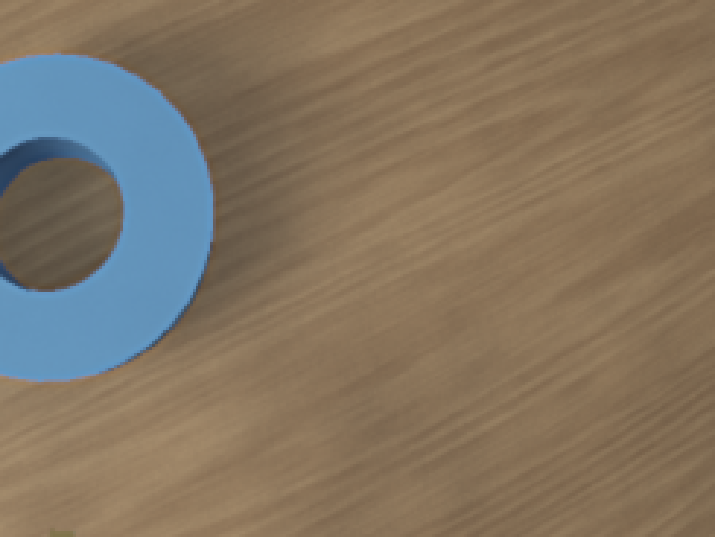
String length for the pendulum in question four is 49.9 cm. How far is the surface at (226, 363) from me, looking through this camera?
18.3 cm
